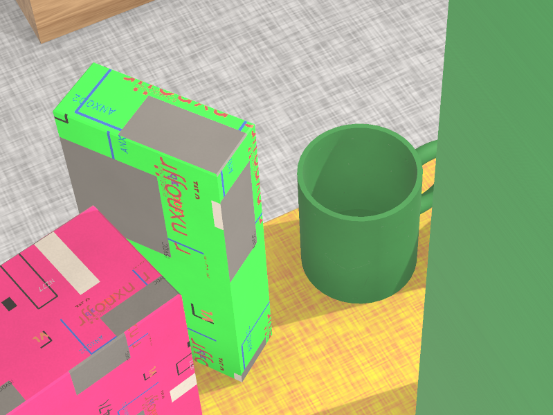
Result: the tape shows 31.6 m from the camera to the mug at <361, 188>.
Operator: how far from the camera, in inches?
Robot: About 31.6 in, going by the photo. Is 31.6 m a typo?
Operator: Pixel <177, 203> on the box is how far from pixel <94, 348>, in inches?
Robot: 5.8 in
